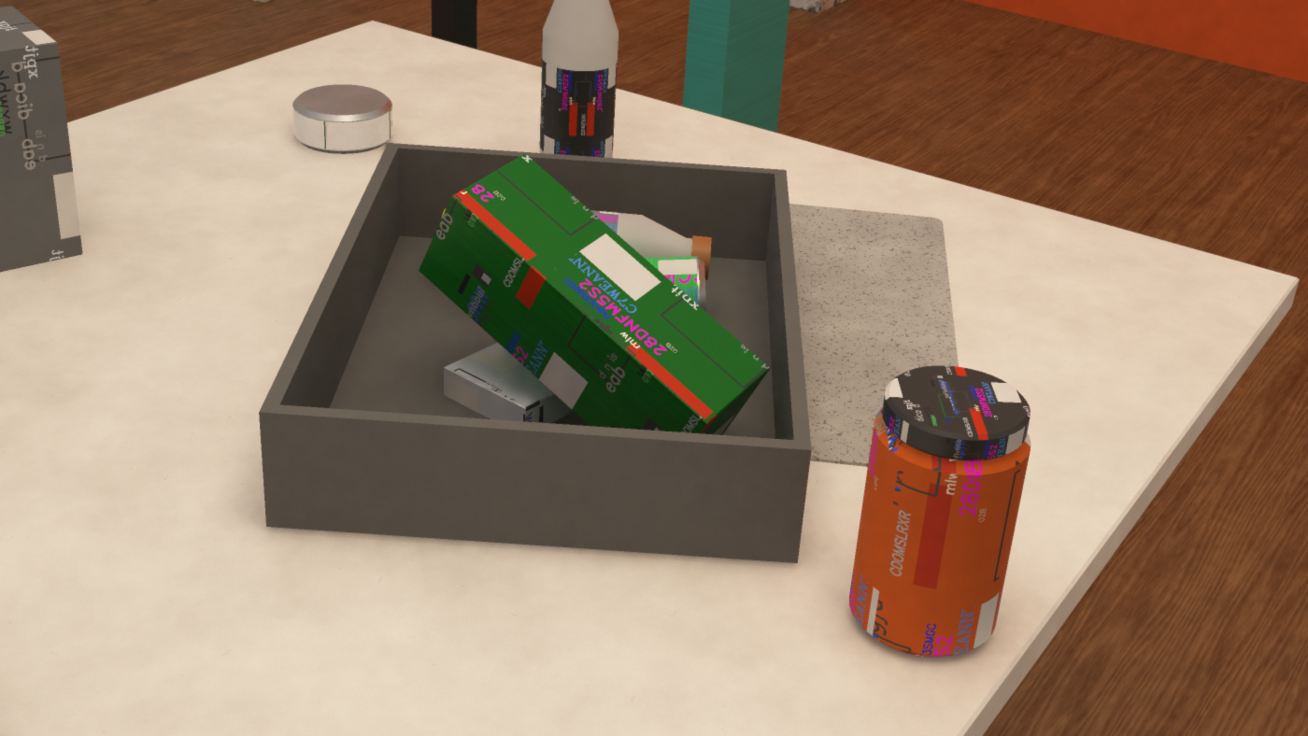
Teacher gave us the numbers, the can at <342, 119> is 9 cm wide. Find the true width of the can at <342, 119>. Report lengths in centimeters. 9 cm
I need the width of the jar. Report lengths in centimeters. Roughly 8 cm
